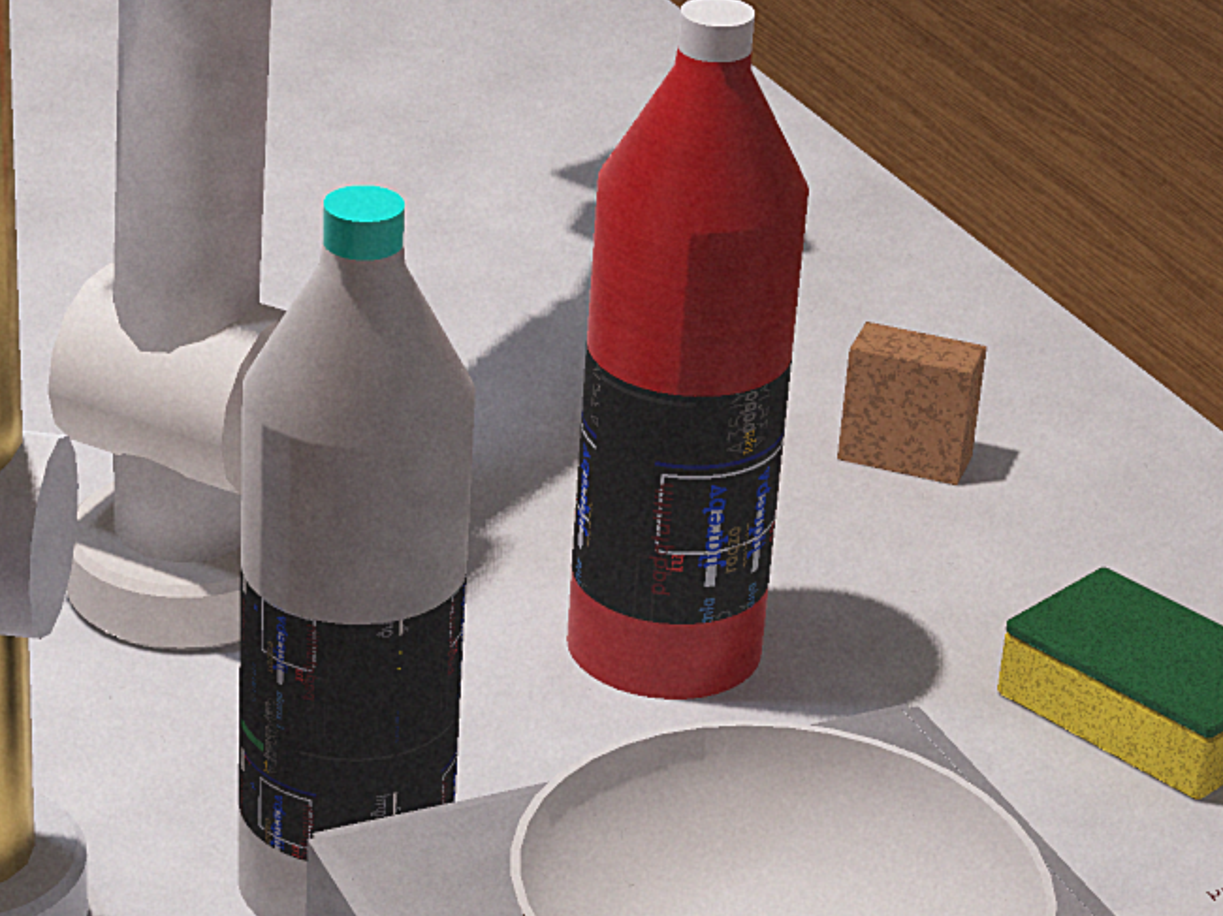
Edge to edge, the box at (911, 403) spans 0.06 metres.
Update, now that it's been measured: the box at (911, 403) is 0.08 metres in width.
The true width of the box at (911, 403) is 0.08 metres.
